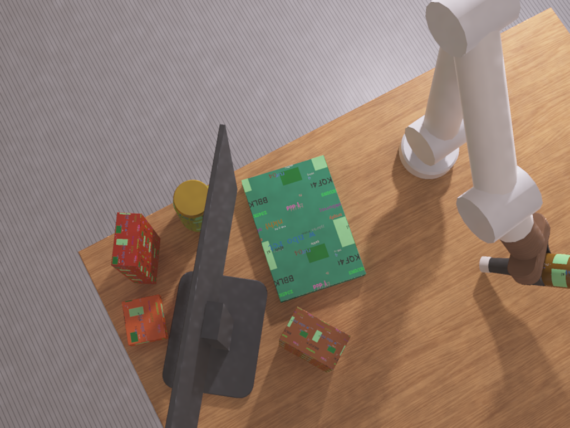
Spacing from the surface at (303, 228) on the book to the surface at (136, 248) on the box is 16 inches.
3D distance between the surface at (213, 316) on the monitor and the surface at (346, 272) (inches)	17
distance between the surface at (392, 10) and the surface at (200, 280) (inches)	76
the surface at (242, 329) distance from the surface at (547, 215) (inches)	30
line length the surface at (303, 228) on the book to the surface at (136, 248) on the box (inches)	16
